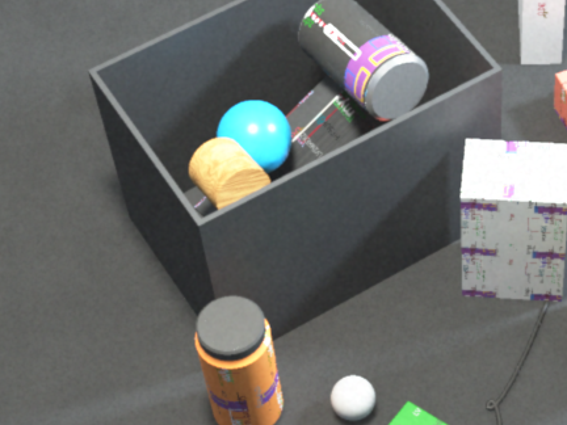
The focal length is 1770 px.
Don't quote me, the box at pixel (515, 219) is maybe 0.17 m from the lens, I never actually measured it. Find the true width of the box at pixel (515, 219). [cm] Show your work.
Depth: about 156.0 cm
Edge pixels: (461, 217), (566, 223)
Size in the image = sqrt((566 - 461)^2 + (223 - 217)^2) = 105 px
Physical size = depth * size in the image / focal length = 156.0 * 105 / 1770 = 9.3 cm
